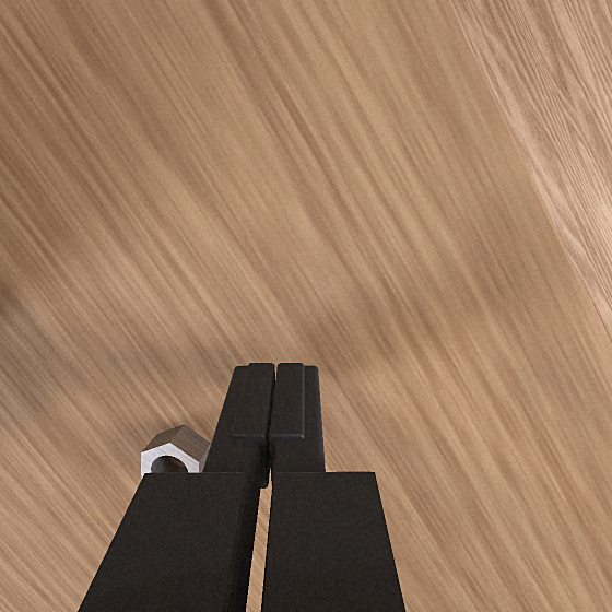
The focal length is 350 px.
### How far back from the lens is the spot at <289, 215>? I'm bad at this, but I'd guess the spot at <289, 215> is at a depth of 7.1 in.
5.1 in.

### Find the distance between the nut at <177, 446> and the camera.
5.8 in.

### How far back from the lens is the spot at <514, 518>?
6 in.

